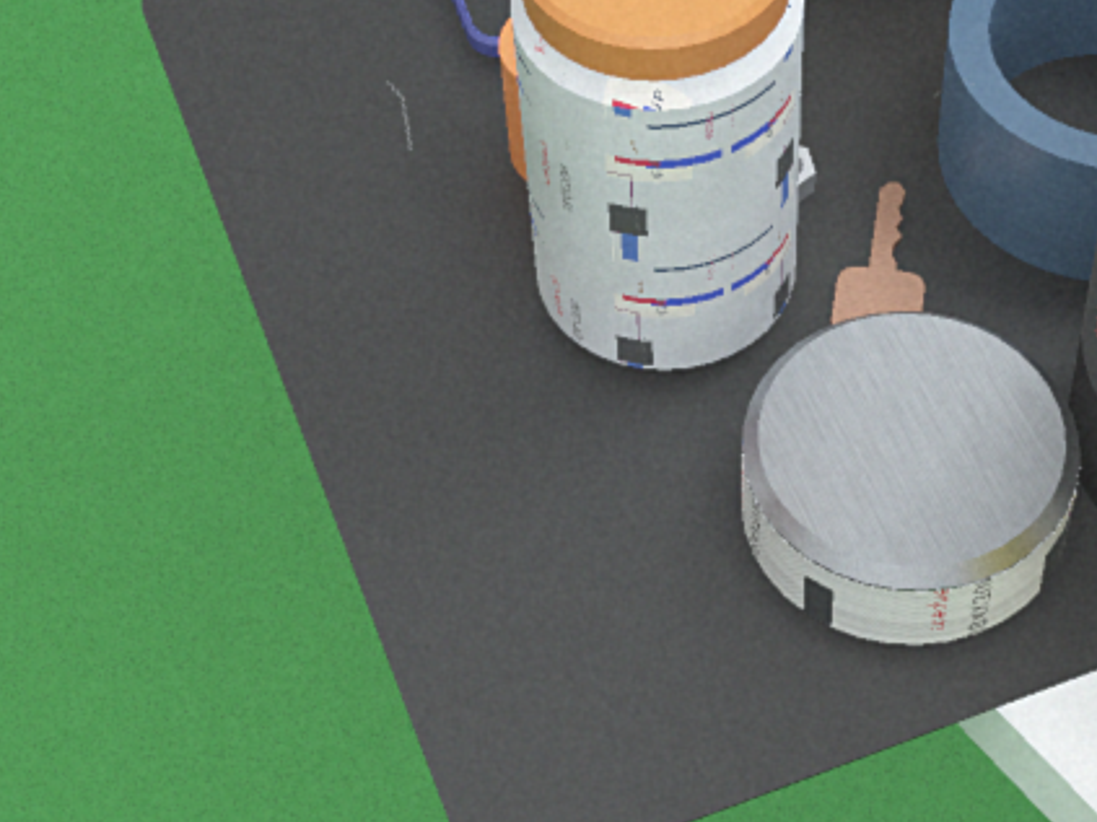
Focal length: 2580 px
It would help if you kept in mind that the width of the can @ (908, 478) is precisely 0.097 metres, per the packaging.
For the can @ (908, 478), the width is 0.097 metres.
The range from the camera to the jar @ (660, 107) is 0.715 metres.
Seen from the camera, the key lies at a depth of 0.84 metres.
